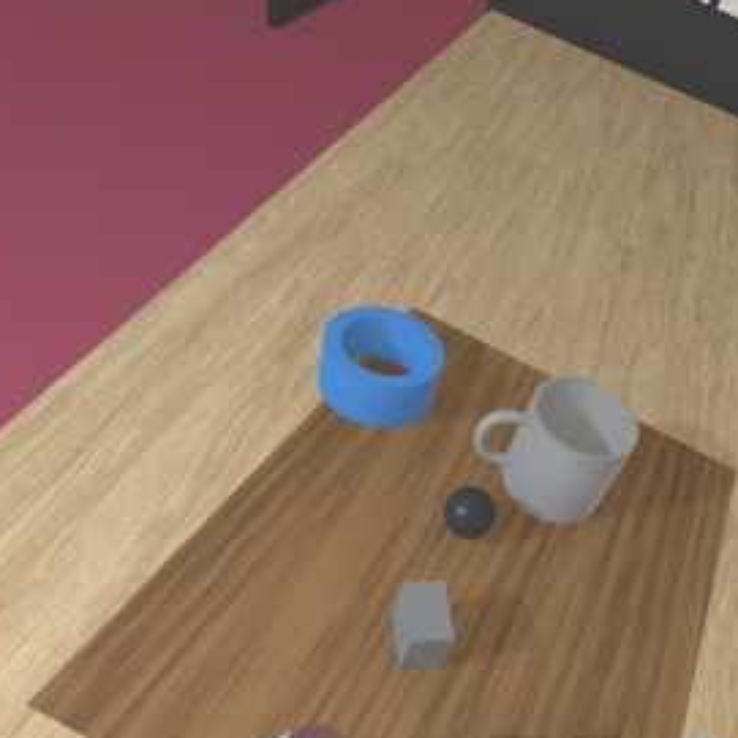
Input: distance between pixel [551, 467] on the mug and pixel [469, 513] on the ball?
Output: Around 76 mm, point to point.
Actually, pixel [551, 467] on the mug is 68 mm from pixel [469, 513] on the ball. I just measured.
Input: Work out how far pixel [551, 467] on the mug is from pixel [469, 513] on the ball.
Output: It comes to 68 mm.
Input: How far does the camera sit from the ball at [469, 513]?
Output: It's 454 mm away.
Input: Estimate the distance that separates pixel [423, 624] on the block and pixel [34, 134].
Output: It comes to 2089 mm.
